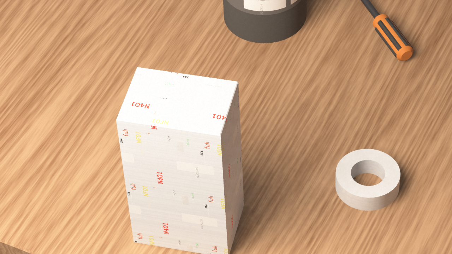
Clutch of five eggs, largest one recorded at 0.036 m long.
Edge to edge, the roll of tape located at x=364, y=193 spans 0.06 m.
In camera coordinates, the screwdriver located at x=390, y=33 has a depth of 1.41 m.
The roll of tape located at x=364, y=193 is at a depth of 1.26 m.
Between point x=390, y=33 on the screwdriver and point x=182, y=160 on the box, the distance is 0.35 m.
